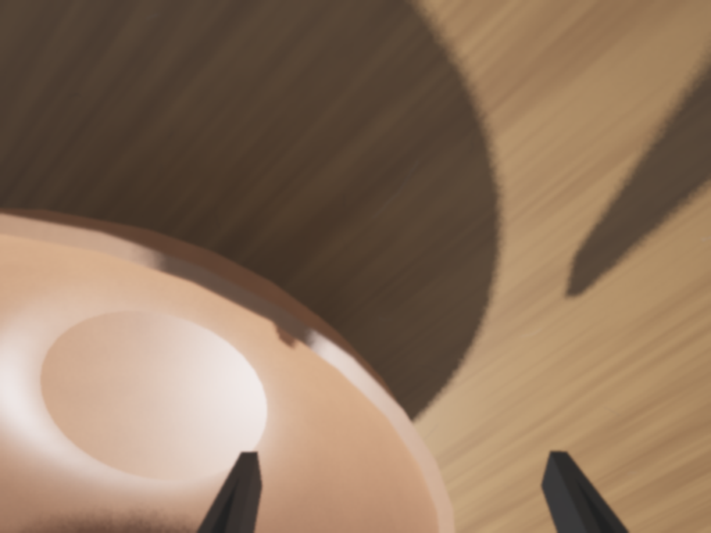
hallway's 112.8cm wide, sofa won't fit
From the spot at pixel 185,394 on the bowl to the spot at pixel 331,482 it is 4.8cm.
